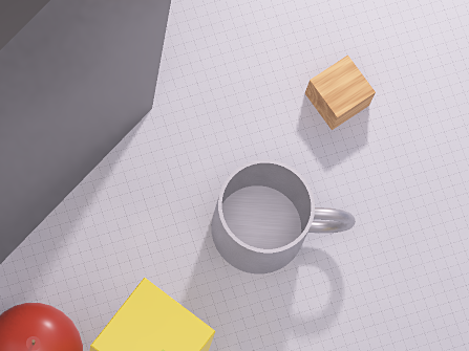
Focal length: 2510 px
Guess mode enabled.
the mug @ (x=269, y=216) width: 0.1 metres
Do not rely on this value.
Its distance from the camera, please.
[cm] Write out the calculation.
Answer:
Physical span ~ 9.2 cm
Edges: (214, 243), (310, 188)
Apparent span = sqrt((310 - 214)**2 + (243 - 188)**2) = 111 px
Depth = focal length * physical span / apparent span = 2510 * 9.2 / 111 = 208.0 cm
